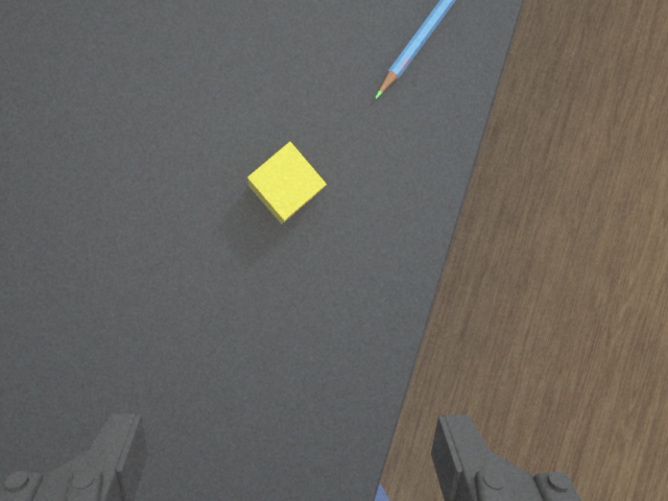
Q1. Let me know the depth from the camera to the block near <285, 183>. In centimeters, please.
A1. 24.1 cm from the camera.

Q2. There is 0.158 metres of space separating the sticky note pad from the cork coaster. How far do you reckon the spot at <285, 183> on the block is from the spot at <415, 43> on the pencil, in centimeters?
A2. Looks like 10.9 cm.

